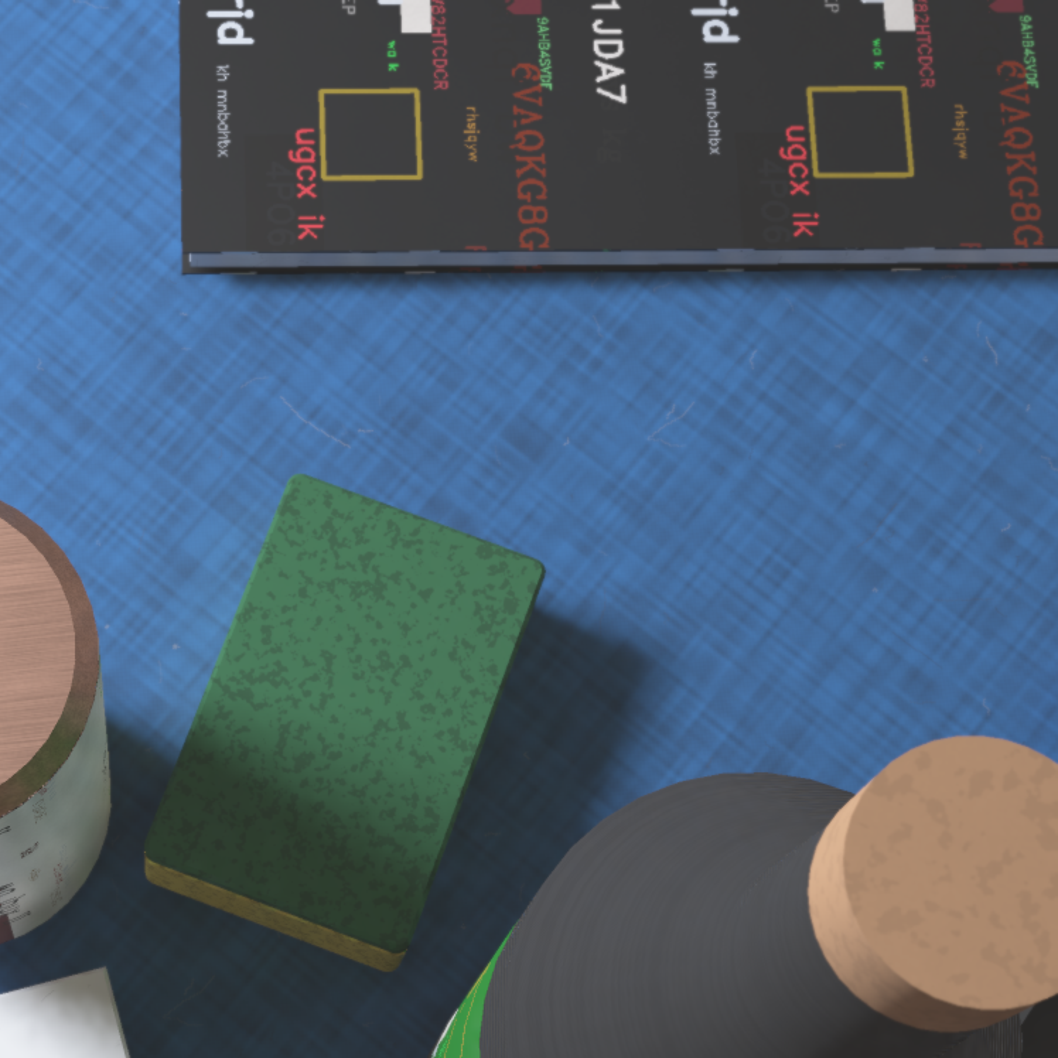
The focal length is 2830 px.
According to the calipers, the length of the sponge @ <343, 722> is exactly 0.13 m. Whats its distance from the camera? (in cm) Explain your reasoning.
Physical size ~ 13.0 cm (as stated)
Edge pixels: (265, 926), (416, 515)
Size in the image = sqrt((416 - 265)**2 + (926 - 515)**2) = 438 px
Distance = focal length * physical size / size in the image = 2830 * 13.0 / 438 = 84.0 cm
